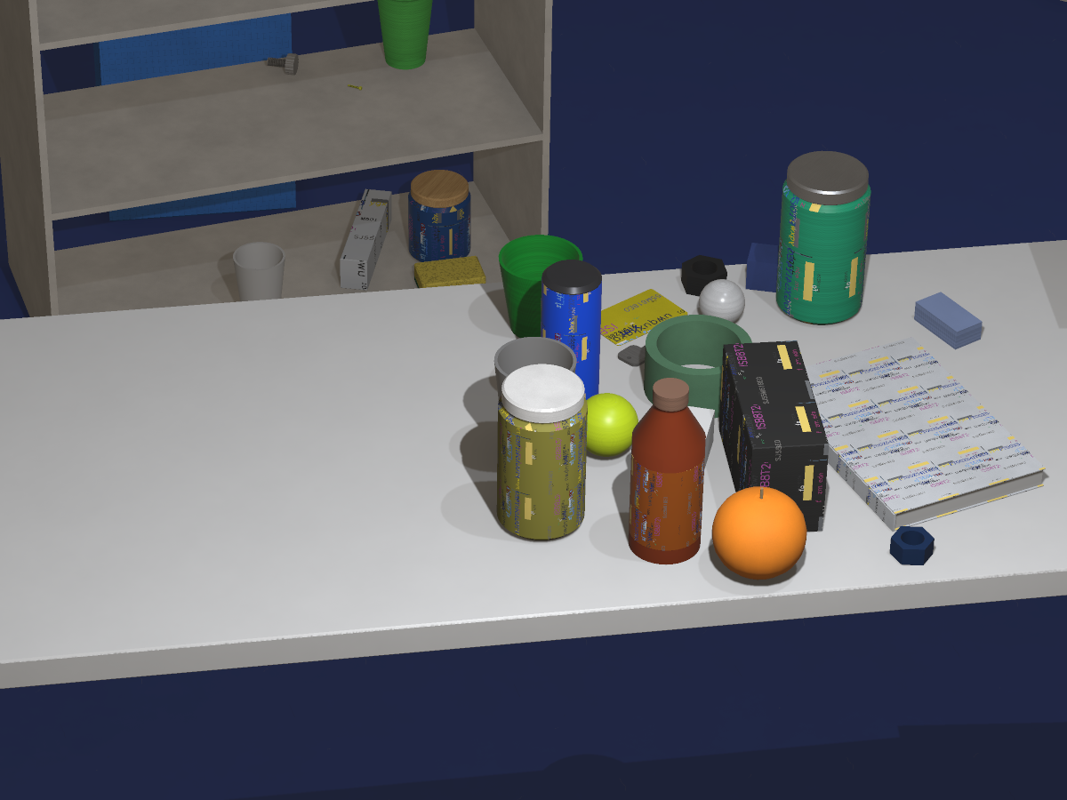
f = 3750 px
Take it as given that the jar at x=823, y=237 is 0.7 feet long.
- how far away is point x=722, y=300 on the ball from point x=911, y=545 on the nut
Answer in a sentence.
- The Euclidean distance from point x=911, y=545 on the nut to point x=722, y=300 on the ball measures 1.6 feet.
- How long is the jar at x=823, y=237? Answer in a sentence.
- Along its longest axis, the jar at x=823, y=237 measures 0.7 feet.
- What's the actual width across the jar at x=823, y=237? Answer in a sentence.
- In reality, the jar at x=823, y=237 is 0.3 feet wide.
